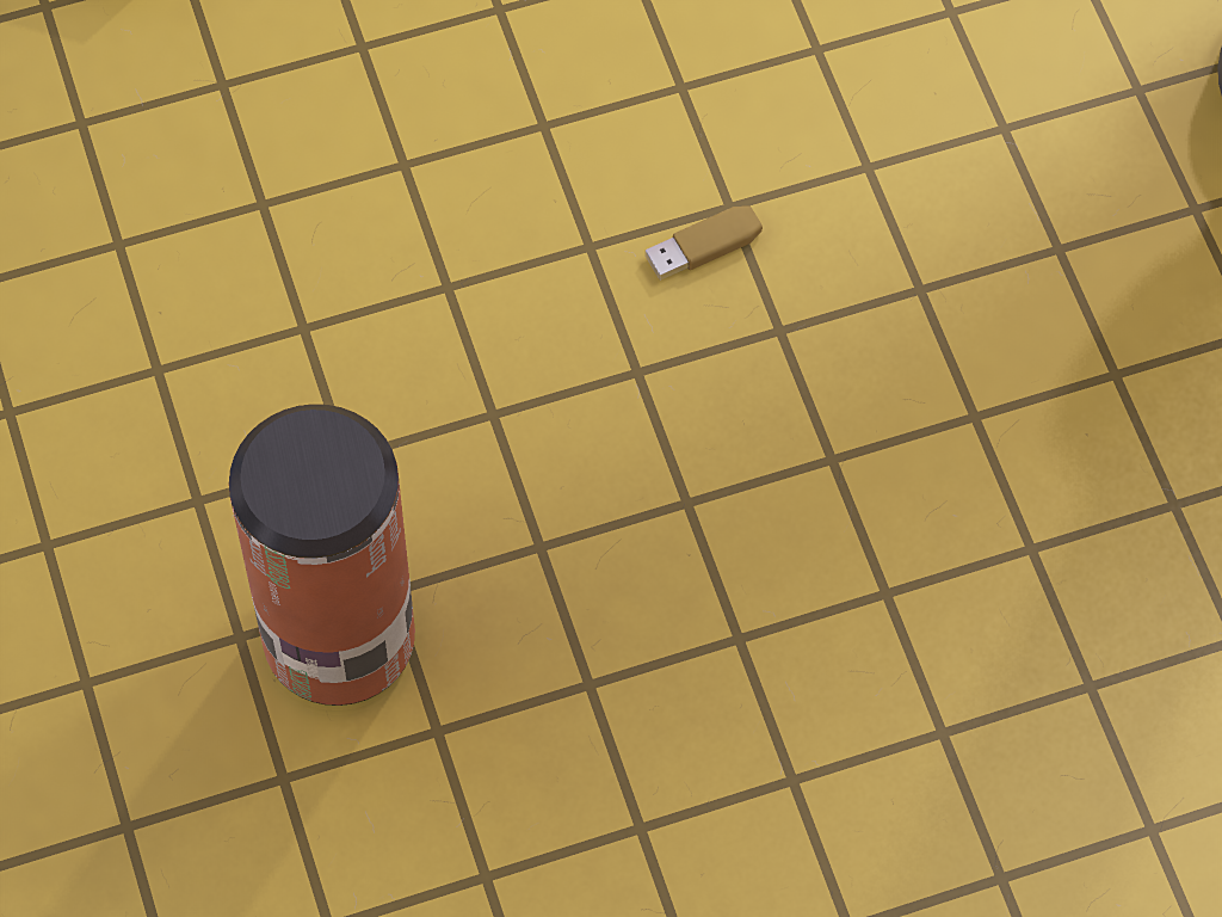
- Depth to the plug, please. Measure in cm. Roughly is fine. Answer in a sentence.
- The range from the camera to the plug is 118 cm.
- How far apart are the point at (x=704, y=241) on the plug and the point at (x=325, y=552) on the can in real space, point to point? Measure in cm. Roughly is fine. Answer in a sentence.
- The distance from the point at (x=704, y=241) on the plug to the point at (x=325, y=552) on the can is 25 cm.
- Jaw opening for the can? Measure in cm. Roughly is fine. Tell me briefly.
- For the can, the width is 5 cm.
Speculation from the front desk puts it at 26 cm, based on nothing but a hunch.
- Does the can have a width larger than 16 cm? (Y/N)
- N.
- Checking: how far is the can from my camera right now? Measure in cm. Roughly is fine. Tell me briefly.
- The can sits 99 cm from the camera.
